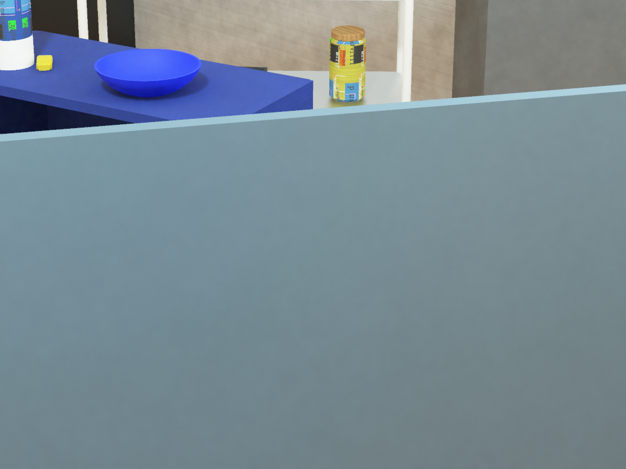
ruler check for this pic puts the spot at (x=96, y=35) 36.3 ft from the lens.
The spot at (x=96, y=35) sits 36.3 ft from the camera.
